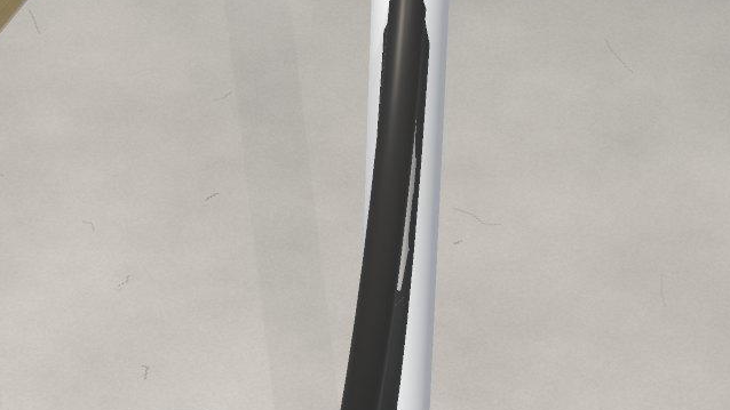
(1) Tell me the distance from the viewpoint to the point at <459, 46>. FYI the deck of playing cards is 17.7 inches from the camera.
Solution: 49 inches
